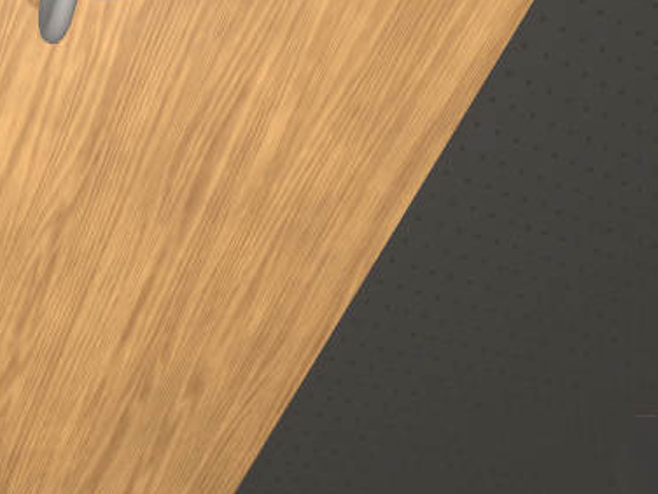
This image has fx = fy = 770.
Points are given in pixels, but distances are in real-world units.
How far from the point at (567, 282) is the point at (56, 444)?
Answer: The segment joining the point at (56, 444) and the point at (567, 282) has a length of 1619 millimetres.
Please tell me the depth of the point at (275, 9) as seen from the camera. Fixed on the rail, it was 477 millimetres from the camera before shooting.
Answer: The depth of the point at (275, 9) is 477 millimetres.
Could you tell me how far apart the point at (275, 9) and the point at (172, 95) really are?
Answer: The straight-line distance between the point at (275, 9) and the point at (172, 95) is 84 millimetres.
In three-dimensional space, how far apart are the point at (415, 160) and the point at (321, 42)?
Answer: The straight-line distance between the point at (415, 160) and the point at (321, 42) is 126 millimetres.
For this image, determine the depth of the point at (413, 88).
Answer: The distance between the lens and the point at (413, 88) is 546 millimetres.
